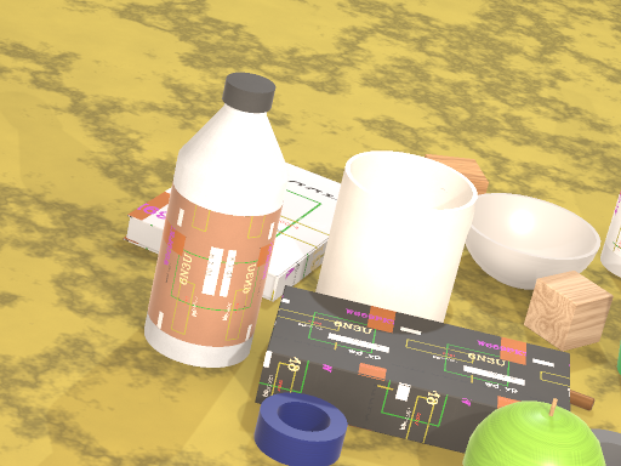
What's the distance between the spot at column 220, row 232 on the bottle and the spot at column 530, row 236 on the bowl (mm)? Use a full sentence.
Going straight from the spot at column 220, row 232 on the bottle to the spot at column 530, row 236 on the bowl covers 354 mm.
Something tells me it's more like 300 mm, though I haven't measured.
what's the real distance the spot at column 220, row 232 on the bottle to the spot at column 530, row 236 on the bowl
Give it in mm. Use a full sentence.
Measured in 3D, the distance from the spot at column 220, row 232 on the bottle to the spot at column 530, row 236 on the bowl is 354 mm.
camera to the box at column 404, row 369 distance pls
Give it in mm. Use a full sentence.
Seen from the camera, the box at column 404, row 369 lies at a depth of 1202 mm.
